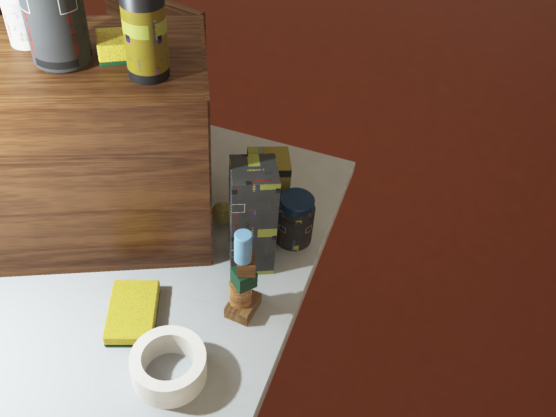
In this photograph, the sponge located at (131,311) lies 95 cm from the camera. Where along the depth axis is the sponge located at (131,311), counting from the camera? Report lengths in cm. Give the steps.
Depth: about 95.0 cm (from the question)
Answer: 95.0 cm
